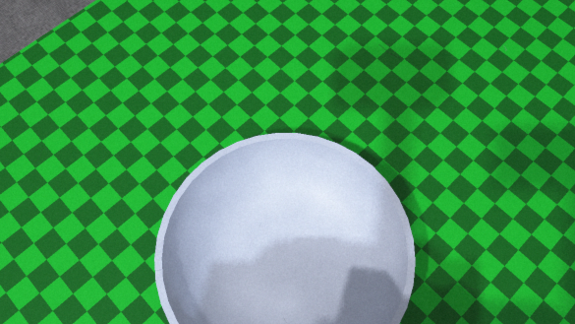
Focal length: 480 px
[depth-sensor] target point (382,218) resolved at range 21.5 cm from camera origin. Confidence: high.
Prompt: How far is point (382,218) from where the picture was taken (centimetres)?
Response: 21.5 cm

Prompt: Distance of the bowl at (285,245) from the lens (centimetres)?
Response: 22.3 cm

